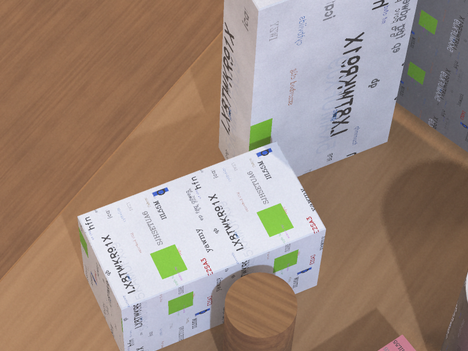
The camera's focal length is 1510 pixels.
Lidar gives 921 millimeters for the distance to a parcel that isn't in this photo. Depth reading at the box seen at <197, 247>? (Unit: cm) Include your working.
Physical size ~ 14.1 cm
Opposite edges: (93, 292), (312, 204)
Apparent size = sqrt((312 - 93)**2 + (292 - 204)**2) = 236 px
Depth = focal length * physical size / apparent size = 1510 * 14.1 / 236 = 90.2 cm
